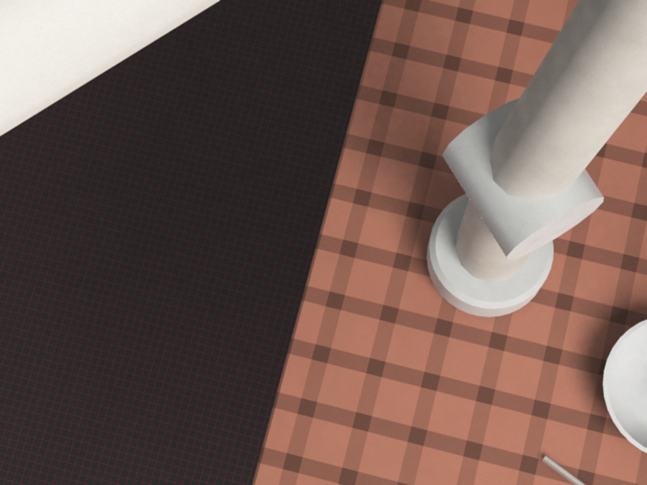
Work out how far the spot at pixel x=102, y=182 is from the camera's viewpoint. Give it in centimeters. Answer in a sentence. The distance from the camera to the spot at pixel x=102, y=182 is 195 cm.
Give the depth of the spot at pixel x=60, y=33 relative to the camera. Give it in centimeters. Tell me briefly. The depth of the spot at pixel x=60, y=33 is 29.7 cm.
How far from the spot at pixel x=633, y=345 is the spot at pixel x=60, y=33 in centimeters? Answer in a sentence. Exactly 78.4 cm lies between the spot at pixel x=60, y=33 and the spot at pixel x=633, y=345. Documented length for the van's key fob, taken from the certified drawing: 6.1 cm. The Euclidean distance from the spot at pixel x=60, y=33 to the spot at pixel x=633, y=345 measures 78.4 cm.
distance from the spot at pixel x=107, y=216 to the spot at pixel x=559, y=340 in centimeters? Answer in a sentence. The Euclidean distance from the spot at pixel x=107, y=216 to the spot at pixel x=559, y=340 measures 116.8 cm.
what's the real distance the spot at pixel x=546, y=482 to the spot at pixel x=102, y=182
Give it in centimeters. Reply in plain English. Straight-line distance, the spot at pixel x=546, y=482 to the spot at pixel x=102, y=182: 123 cm.
